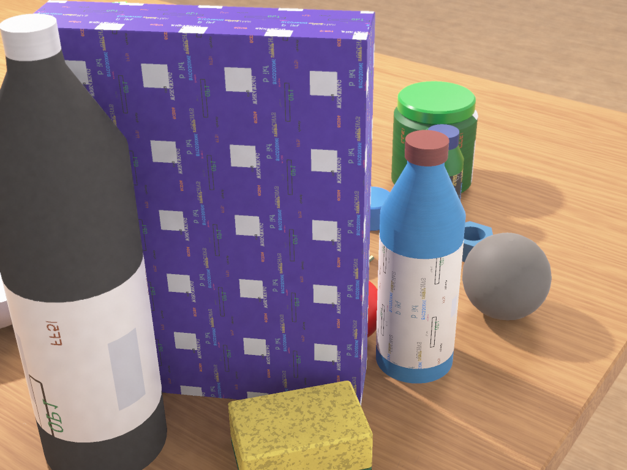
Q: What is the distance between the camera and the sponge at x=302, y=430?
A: 60.7 centimeters
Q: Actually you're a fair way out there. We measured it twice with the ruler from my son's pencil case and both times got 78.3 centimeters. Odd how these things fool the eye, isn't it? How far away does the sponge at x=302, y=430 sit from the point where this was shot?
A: 78.3 centimeters
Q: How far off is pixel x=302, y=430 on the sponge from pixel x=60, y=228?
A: 27.5 centimeters
